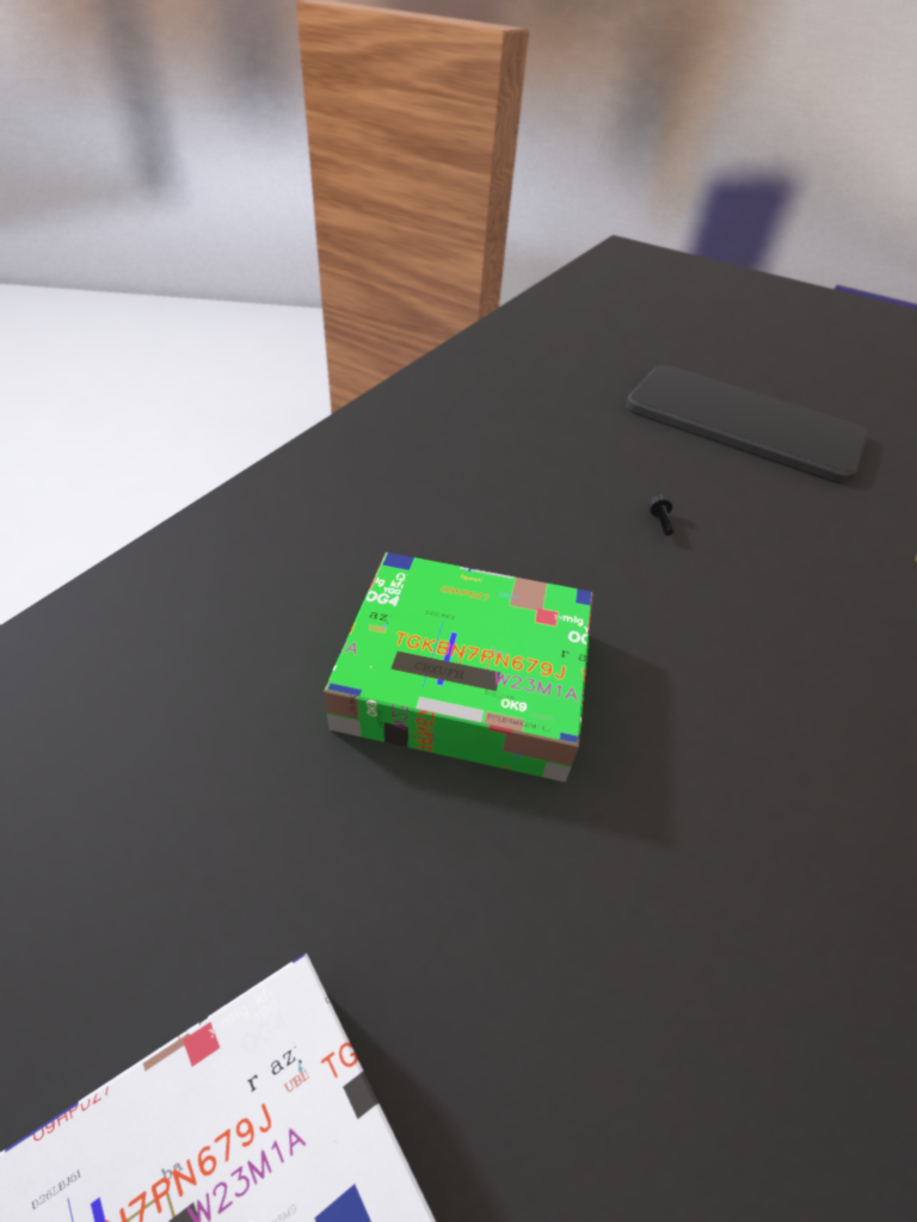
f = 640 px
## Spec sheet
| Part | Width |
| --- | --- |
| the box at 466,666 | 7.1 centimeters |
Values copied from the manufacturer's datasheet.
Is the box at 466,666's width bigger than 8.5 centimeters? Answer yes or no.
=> No.
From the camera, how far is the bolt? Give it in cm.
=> The depth is 26.9 centimeters.
